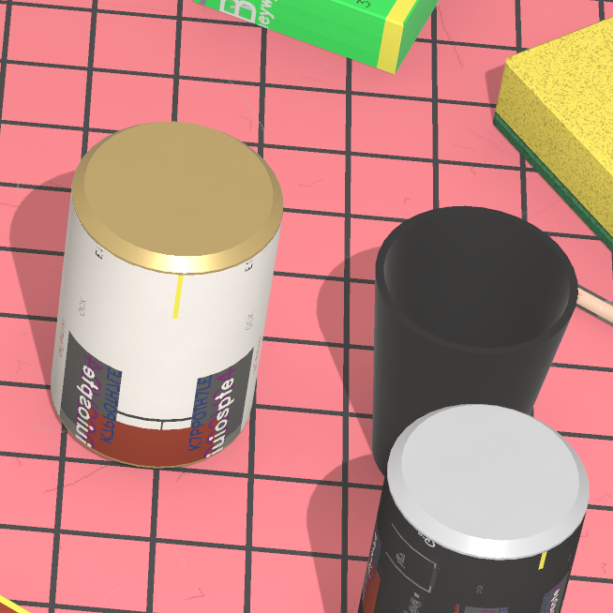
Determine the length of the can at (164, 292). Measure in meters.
0.13
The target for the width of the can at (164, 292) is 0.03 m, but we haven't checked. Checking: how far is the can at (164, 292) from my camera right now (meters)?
1.44
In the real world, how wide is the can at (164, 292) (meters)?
0.07
